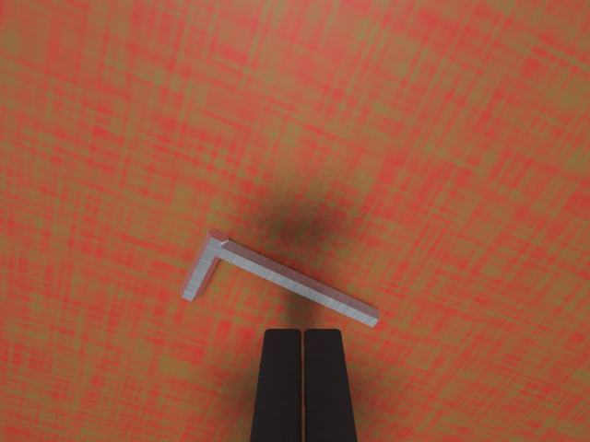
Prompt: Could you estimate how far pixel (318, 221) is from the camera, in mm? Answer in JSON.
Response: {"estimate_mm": 138}

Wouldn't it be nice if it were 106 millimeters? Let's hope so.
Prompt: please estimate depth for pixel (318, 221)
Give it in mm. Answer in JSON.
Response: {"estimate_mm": 138}

